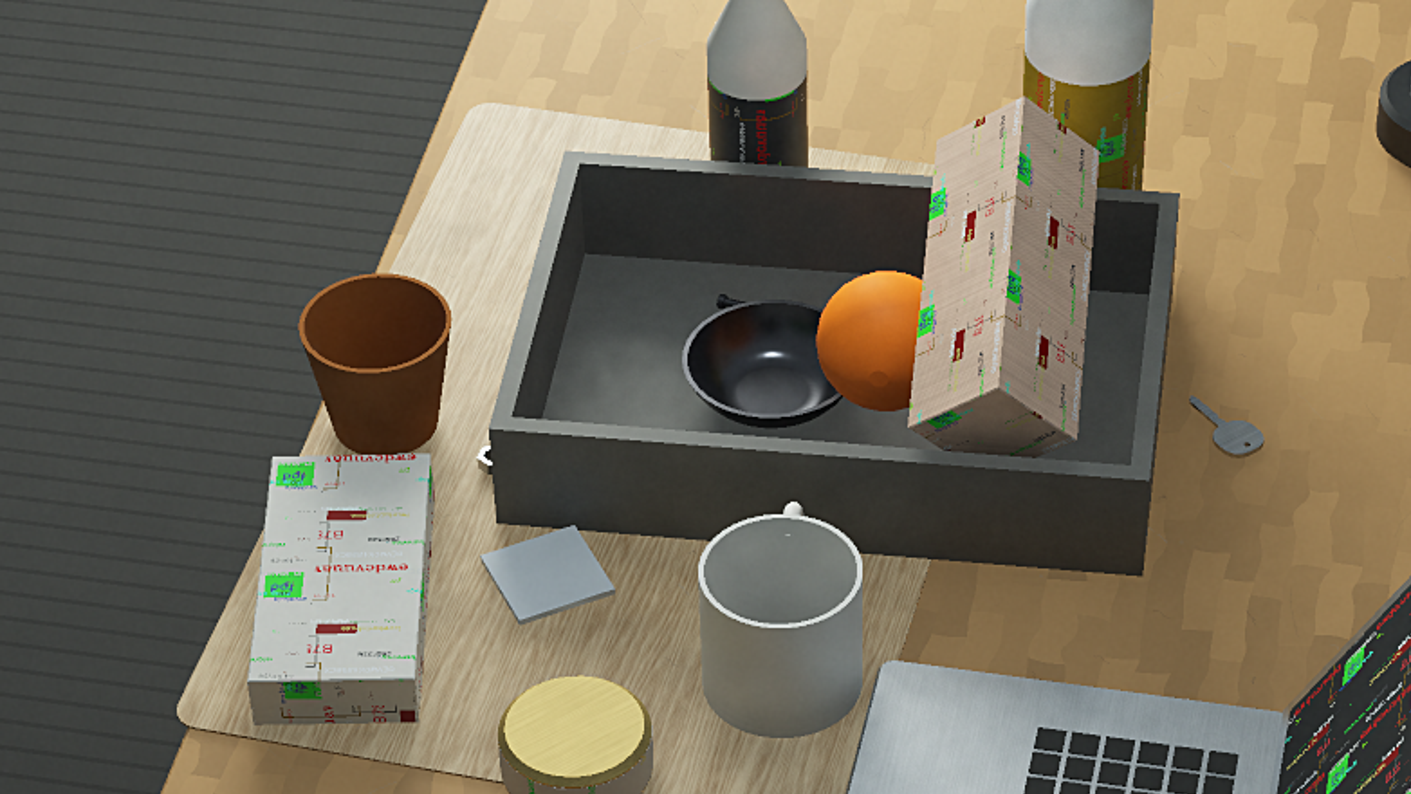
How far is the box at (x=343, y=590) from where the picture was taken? 2.34 m.
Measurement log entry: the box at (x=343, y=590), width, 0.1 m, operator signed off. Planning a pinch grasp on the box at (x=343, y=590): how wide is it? 0.1 m.
